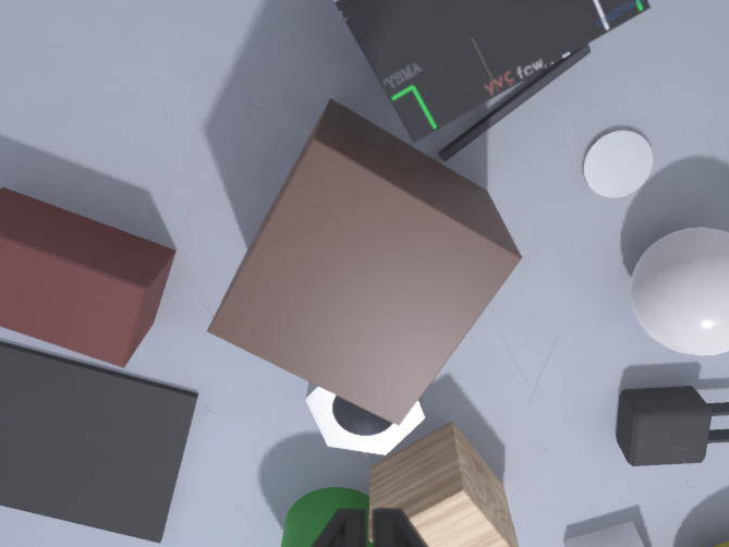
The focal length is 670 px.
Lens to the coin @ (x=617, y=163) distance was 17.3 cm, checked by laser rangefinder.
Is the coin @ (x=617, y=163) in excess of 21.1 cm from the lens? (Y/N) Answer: N
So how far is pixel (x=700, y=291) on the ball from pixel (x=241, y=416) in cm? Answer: 13.5
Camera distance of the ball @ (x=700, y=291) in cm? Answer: 15.6
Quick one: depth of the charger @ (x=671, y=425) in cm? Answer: 18.9
